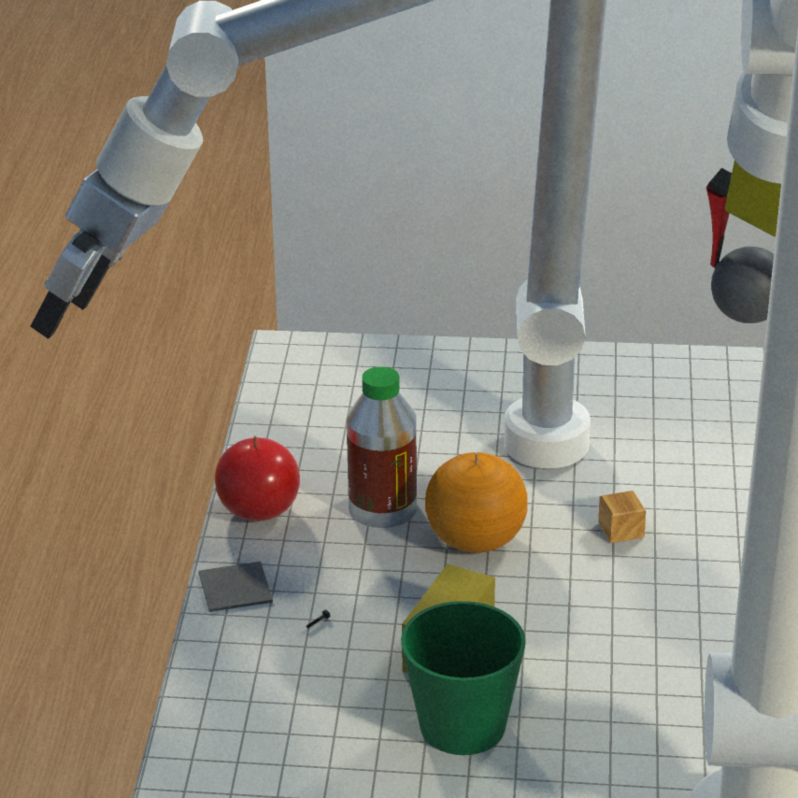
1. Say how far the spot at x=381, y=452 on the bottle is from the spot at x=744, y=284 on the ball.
Around 34 cm
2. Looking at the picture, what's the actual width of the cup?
Around 8 cm
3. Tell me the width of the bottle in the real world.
Around 6 cm
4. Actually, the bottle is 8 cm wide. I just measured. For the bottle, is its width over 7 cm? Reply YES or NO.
YES
